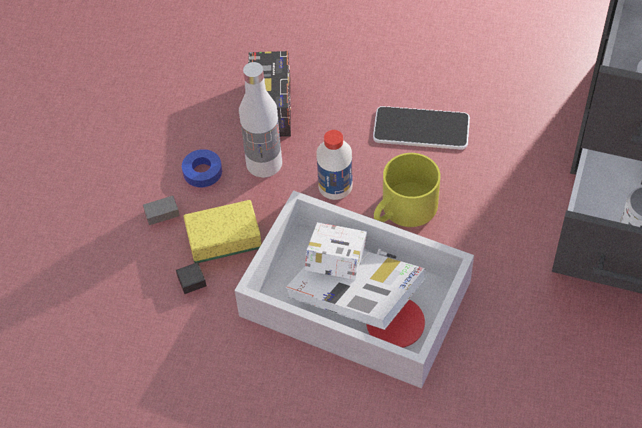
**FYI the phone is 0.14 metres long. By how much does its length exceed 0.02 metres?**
0.12 metres

